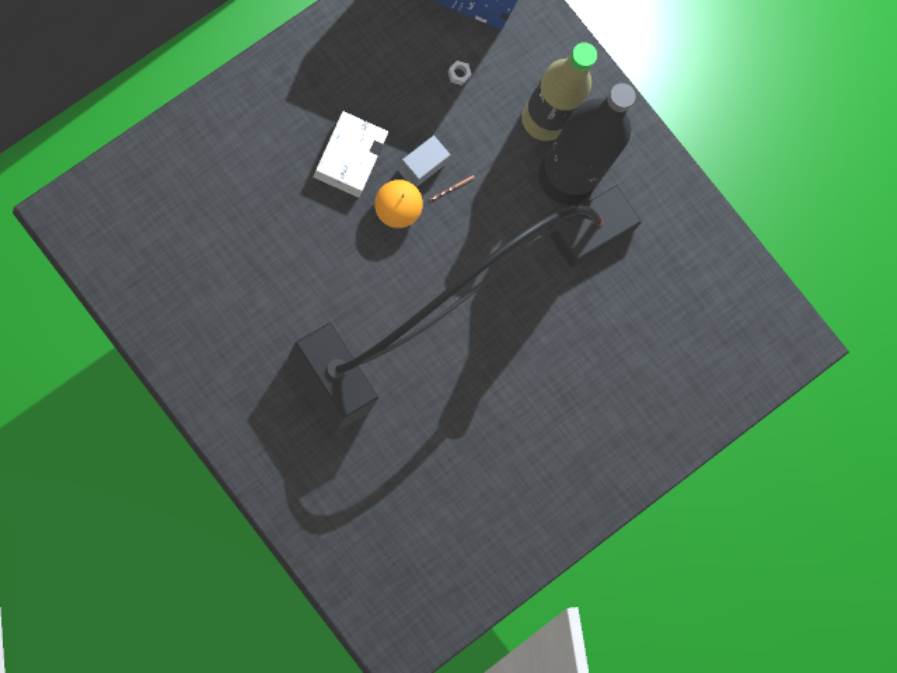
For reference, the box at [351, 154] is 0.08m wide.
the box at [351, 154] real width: 0.08m
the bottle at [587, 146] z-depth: 4.38m
